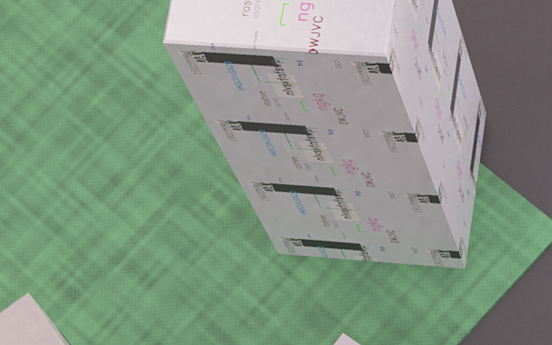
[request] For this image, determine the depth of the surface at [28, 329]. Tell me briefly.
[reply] The camera is separated from the surface at [28, 329] by 954 millimeters.
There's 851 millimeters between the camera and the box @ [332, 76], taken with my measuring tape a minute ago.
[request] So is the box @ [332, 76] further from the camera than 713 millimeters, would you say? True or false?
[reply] true
